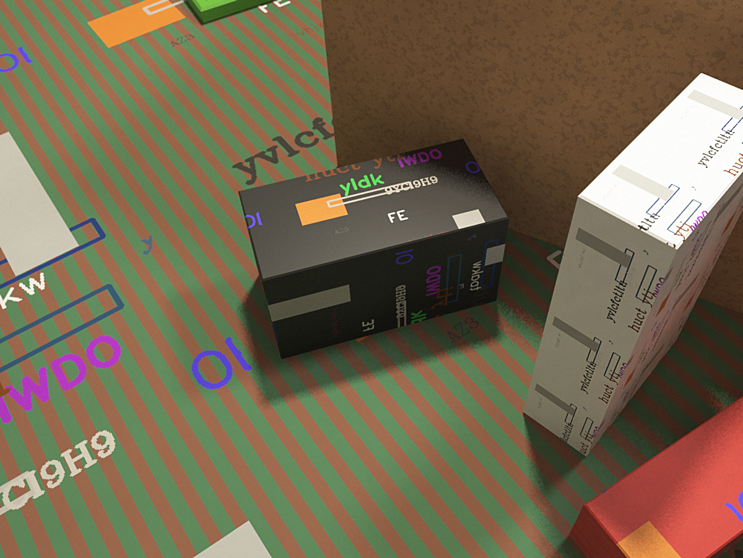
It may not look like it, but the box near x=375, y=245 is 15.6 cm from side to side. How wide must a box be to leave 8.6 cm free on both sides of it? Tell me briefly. It works out to 32.8 cm.
